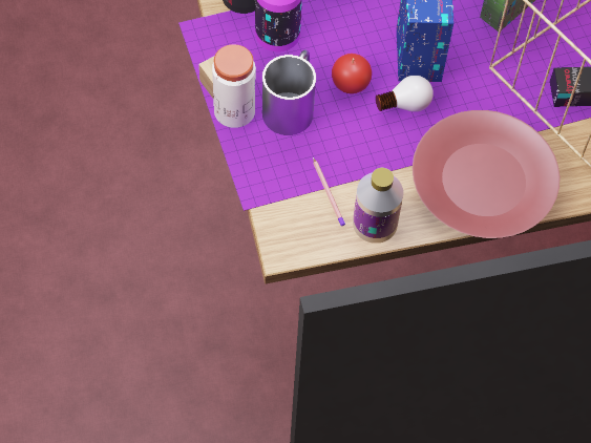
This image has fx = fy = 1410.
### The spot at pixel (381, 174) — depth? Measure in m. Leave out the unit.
1.9

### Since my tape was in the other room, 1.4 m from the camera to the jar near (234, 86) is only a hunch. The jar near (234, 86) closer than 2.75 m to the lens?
yep

